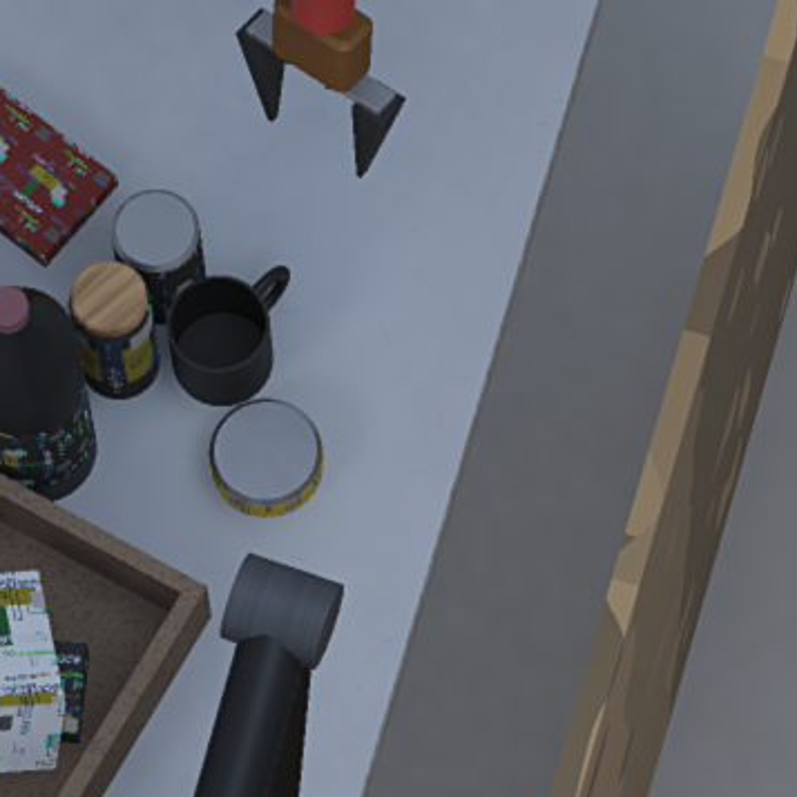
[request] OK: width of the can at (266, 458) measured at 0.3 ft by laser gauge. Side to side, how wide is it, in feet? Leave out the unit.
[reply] 0.3
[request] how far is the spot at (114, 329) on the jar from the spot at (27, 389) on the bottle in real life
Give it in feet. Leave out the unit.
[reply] 0.5
